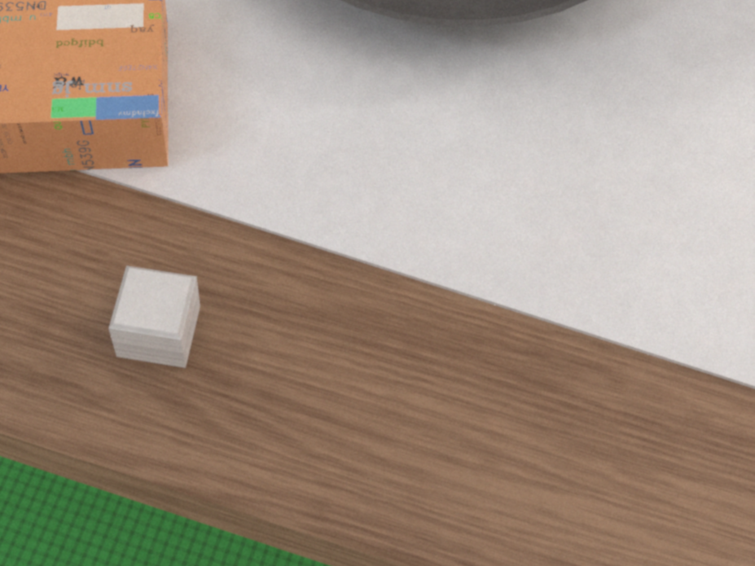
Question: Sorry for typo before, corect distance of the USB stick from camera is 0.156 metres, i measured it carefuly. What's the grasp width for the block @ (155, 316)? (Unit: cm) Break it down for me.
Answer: Depth ~ 30.6 cm
Edges: (114, 309), (195, 323)
Apparent span = sqrt((195 - 114)**2 + (323 - 309)**2) = 82 px
Focal length ~ 1040 px
Actual span = depth * apparent span / focal length = 30.6 * 82 / 1040 = 2.4 cm
